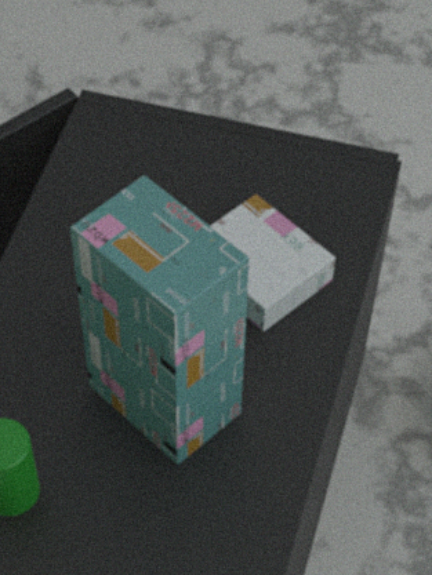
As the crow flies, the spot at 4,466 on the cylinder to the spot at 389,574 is 45.5 centimeters.
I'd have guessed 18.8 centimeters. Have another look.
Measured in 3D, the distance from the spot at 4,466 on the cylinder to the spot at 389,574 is 45.5 centimeters.
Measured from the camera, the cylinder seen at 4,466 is 80 centimeters away.
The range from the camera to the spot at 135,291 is 76.2 centimeters.
